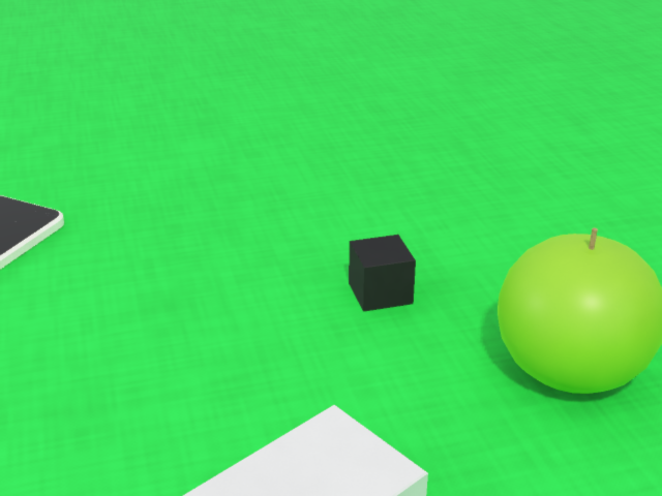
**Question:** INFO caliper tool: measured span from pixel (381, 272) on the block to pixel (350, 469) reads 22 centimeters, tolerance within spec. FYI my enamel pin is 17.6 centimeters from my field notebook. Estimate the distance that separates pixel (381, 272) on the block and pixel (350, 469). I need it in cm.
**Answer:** 22 centimeters

